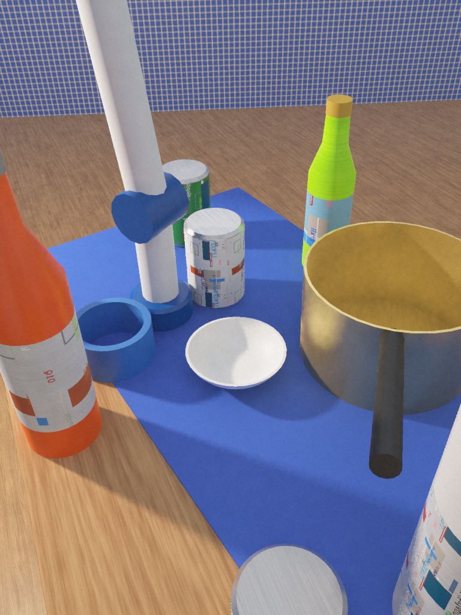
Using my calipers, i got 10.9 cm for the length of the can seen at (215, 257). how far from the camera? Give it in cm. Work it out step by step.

Real size ~ 10.9 cm (given)
Endpoints: (213, 208), (214, 308)
Apparent size = sqrt((214 - 213)**2 + (308 - 208)**2) = 100 px
Focal length ~ 560 px
Depth = focal length * real size / apparent size = 560 * 10.9 / 100 = 61.0 cm
